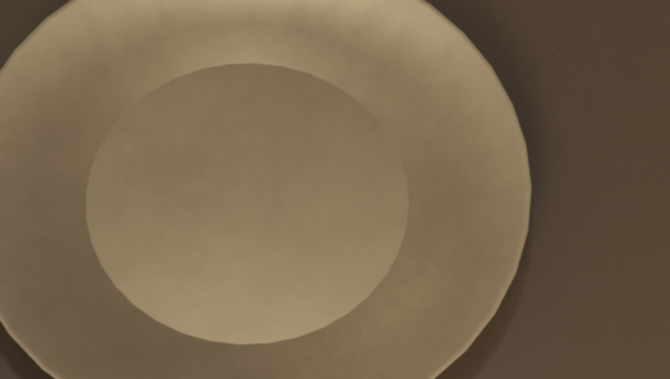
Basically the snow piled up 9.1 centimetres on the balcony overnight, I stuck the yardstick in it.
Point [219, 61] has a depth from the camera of 100.2 centimetres.
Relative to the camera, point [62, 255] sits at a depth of 94.2 centimetres.
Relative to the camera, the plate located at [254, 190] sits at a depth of 96.7 centimetres.
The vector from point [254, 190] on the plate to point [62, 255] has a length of 9.5 centimetres.
